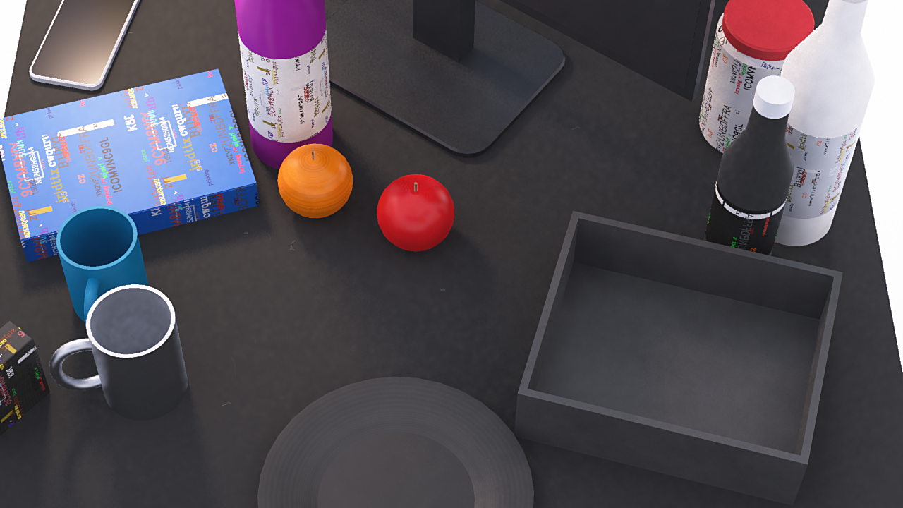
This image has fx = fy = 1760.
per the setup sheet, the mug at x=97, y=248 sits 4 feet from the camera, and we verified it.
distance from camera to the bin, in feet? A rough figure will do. 4 feet.
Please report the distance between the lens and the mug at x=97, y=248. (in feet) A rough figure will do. 4 feet.
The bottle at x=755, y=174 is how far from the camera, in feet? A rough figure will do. 4 feet.
